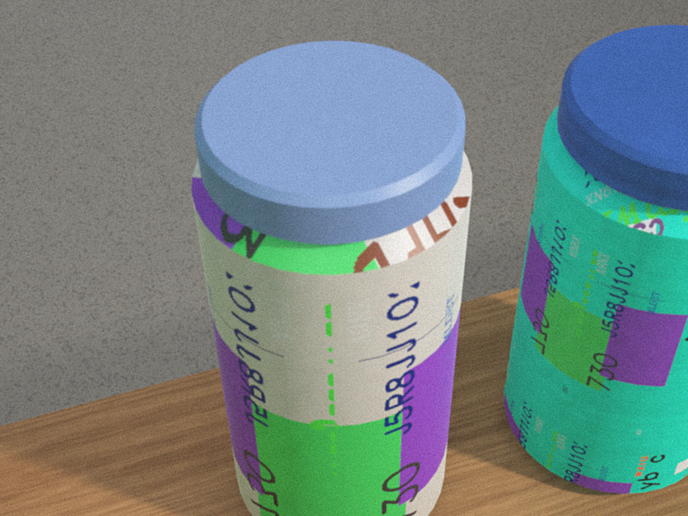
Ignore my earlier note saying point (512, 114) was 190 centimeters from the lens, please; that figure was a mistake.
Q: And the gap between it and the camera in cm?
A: Seen from the camera, point (512, 114) lies at a depth of 200 centimeters.
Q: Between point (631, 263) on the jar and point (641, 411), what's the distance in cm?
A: As the crow flies, point (631, 263) on the jar to point (641, 411) is 6 centimeters.
